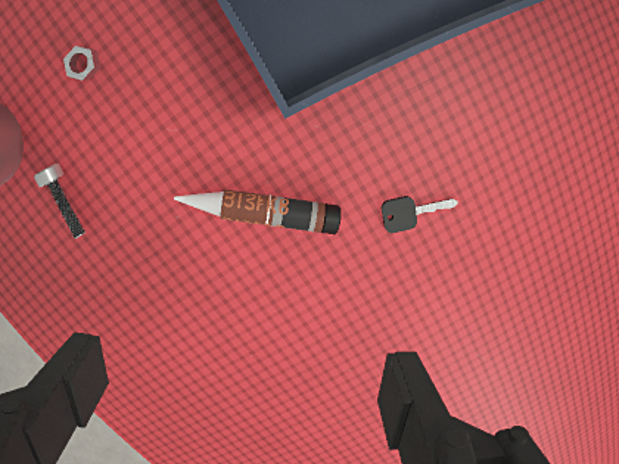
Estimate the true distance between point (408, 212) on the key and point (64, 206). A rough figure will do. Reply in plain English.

The vector from point (408, 212) on the key to point (64, 206) has a length of 9 inches.

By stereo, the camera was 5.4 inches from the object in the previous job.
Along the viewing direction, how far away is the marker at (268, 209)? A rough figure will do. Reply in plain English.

The camera depth at the marker at (268, 209) is 10 inches.

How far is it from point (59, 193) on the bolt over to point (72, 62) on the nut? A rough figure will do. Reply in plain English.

Point (59, 193) on the bolt and point (72, 62) on the nut are 3 inches apart.

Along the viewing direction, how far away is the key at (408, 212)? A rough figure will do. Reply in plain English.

Relative to the camera, the key at (408, 212) sits at a depth of 11 inches.

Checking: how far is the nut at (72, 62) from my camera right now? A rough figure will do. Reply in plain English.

The distance from the camera to the nut at (72, 62) is 9 inches.

